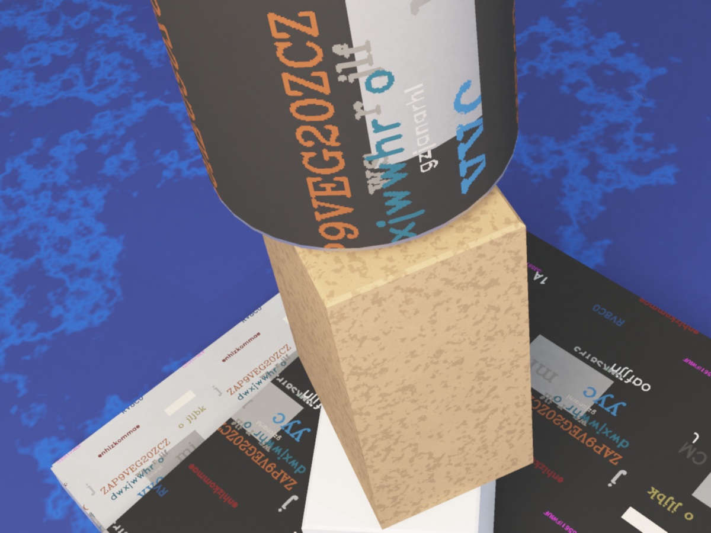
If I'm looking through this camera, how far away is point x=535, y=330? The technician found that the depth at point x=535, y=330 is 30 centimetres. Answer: 30 centimetres.
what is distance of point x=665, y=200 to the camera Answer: Depth: 35.1 centimetres.
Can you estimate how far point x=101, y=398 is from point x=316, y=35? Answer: 21.6 centimetres
